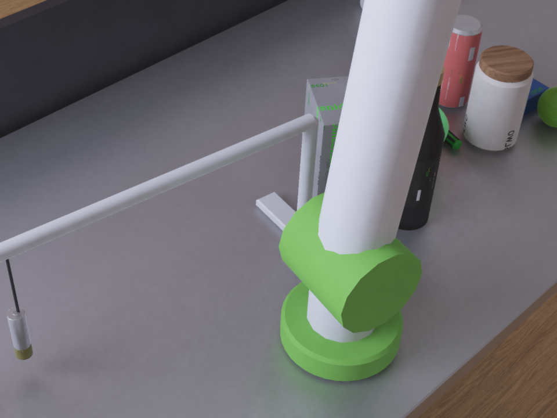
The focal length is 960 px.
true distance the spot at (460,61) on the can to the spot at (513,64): 102 millimetres
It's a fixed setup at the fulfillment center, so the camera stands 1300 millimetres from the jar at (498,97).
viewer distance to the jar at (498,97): 1300 millimetres
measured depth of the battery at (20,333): 994 millimetres
